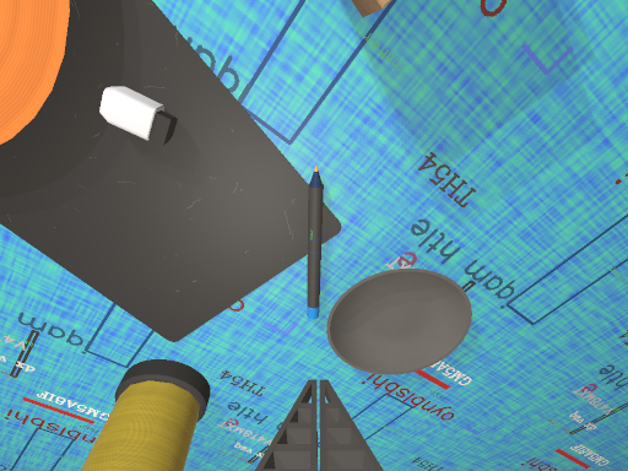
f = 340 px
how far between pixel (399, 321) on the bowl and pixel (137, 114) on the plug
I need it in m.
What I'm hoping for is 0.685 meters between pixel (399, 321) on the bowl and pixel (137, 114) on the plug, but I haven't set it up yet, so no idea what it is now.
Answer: Roughly 0.262 meters in a straight line.
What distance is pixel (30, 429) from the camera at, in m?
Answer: Estimated at 0.392 meters.
